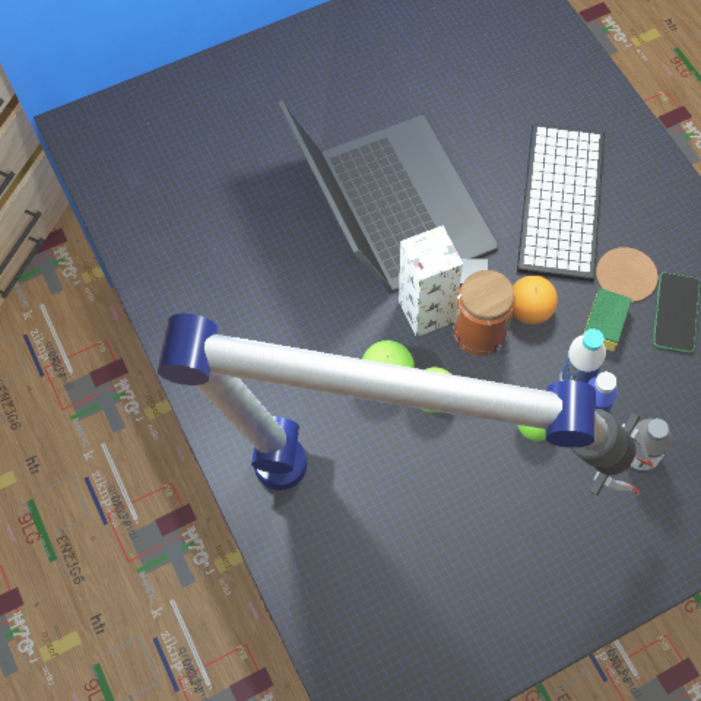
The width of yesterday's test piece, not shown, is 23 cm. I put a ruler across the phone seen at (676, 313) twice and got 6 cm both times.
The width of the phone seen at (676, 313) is 6 cm.
